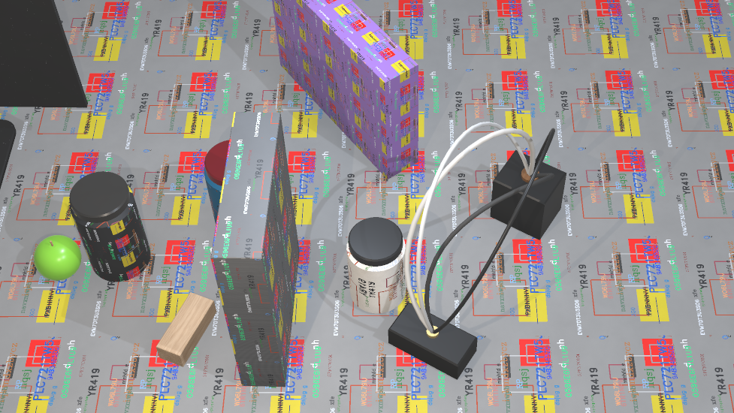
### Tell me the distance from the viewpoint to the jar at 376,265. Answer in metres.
1.5 metres

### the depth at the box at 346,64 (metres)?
1.64 metres

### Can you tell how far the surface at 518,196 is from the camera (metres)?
1.61 metres

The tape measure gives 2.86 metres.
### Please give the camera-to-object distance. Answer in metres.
2.86 metres

